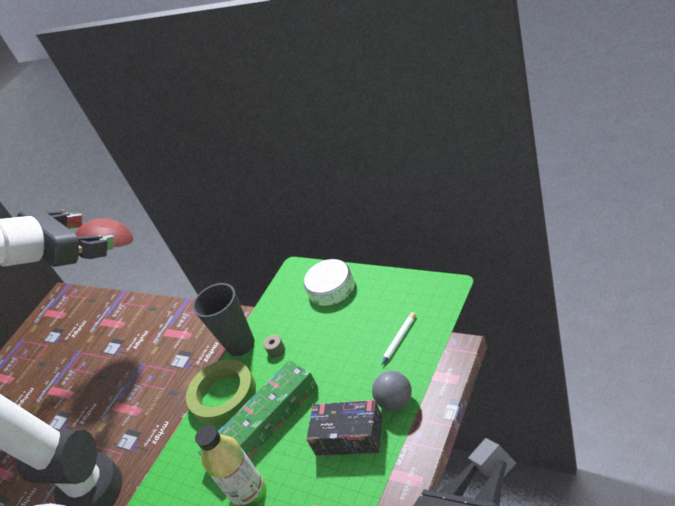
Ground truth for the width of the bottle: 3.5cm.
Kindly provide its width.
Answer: 3.5cm.
